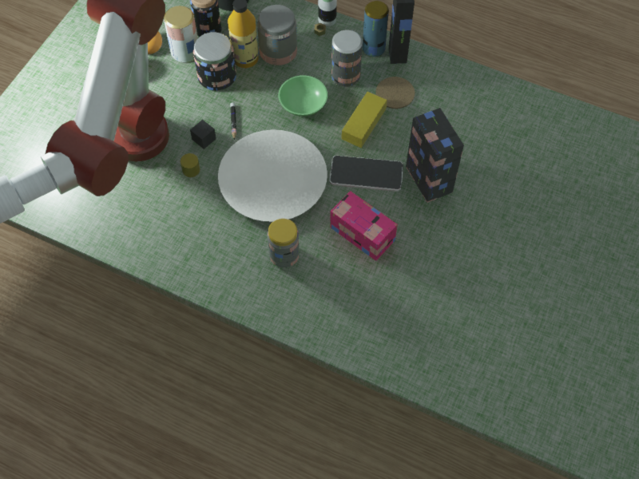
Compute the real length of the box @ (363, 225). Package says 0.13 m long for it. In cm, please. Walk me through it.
Actual size = 13.0 cm (as stated)
Answer: 13.0 cm
